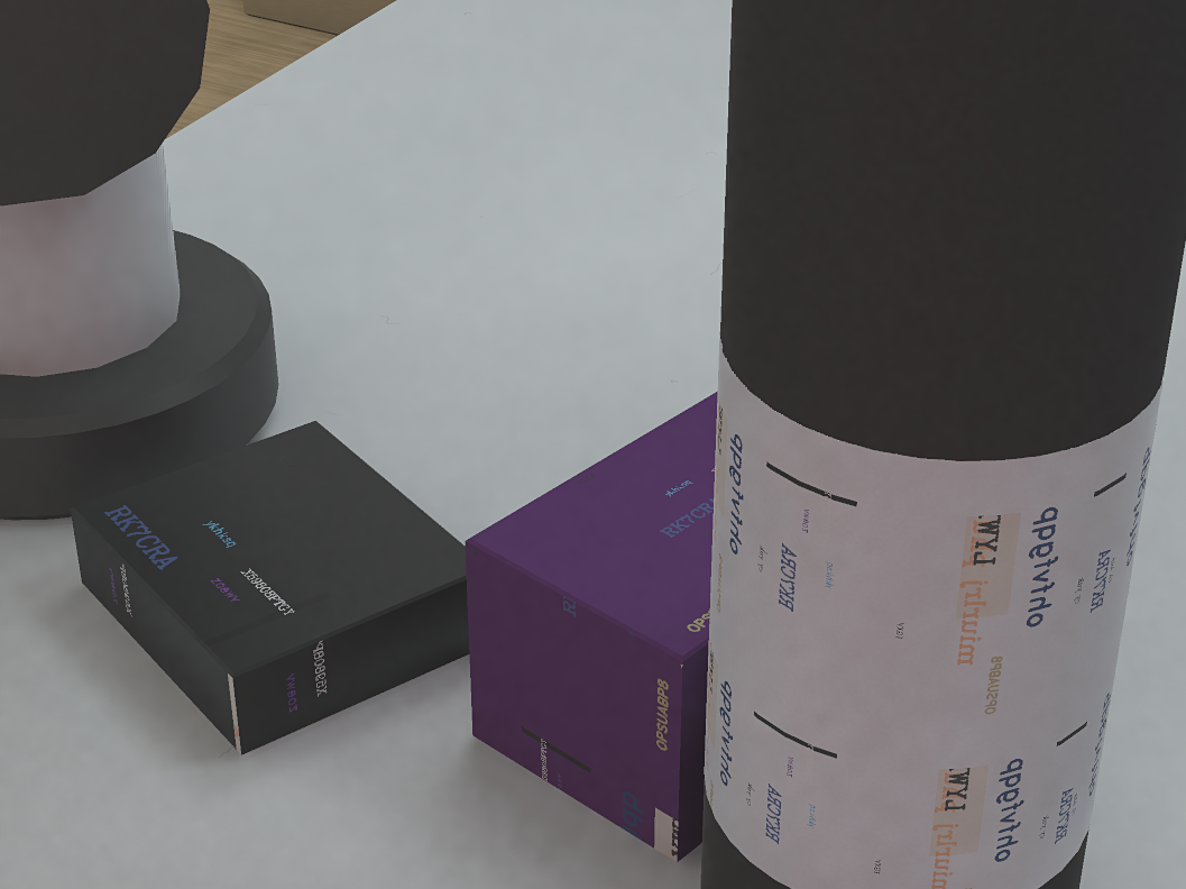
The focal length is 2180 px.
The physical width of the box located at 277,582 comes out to 8 cm.
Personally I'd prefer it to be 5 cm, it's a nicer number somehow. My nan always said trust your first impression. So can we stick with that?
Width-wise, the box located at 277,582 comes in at 8 cm.
